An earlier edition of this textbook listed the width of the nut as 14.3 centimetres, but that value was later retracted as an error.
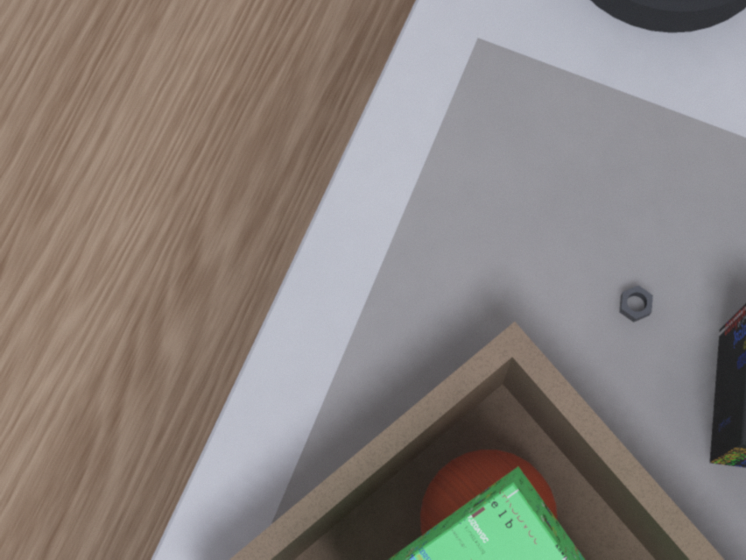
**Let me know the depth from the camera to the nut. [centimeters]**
72.9

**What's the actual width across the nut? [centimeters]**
1.8

